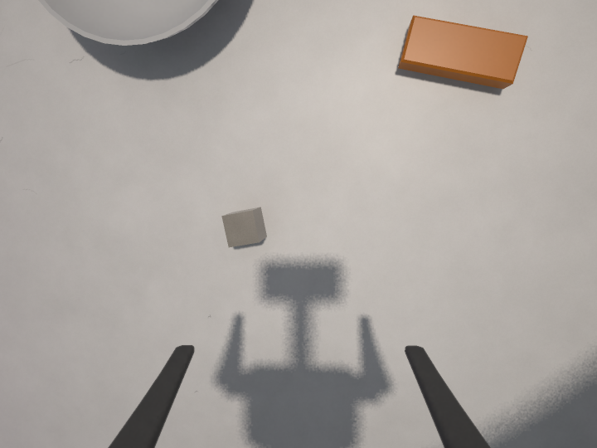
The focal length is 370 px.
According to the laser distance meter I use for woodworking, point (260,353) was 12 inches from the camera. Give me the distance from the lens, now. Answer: 12 inches.
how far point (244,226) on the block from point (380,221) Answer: About 4 inches.
